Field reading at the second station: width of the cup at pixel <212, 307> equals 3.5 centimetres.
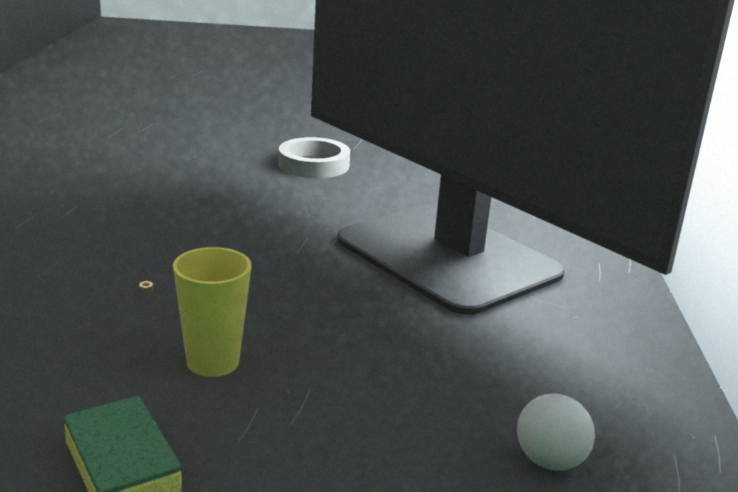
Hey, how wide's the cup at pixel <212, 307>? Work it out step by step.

Physical size ≈ 3.5 cm (given)
There's nothing to calculate: the width is 3.5 cm.
